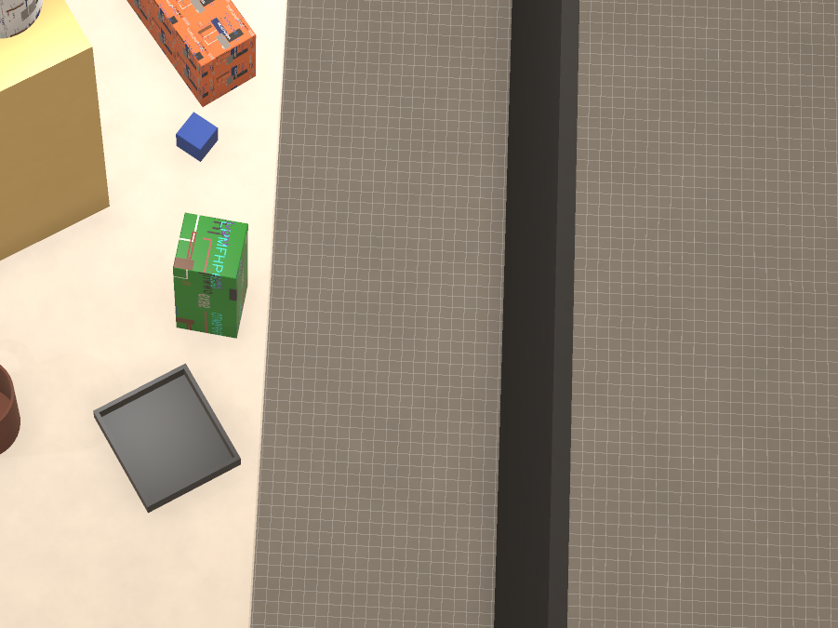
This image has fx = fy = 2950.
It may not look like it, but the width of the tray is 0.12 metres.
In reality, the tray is 0.12 metres wide.
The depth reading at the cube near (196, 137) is 3.39 metres.
